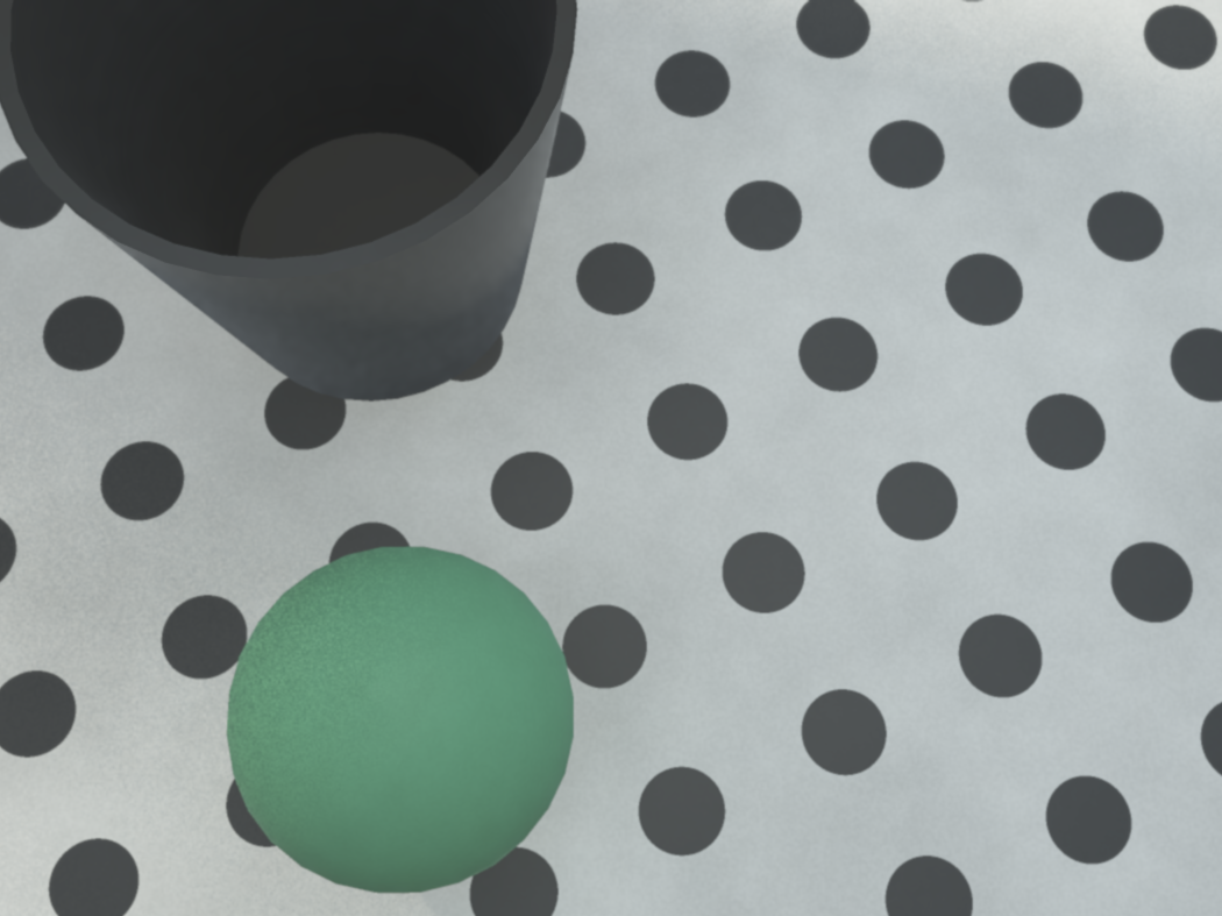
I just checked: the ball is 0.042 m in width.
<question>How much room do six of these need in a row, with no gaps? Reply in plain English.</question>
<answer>That would be 0.252 m.</answer>
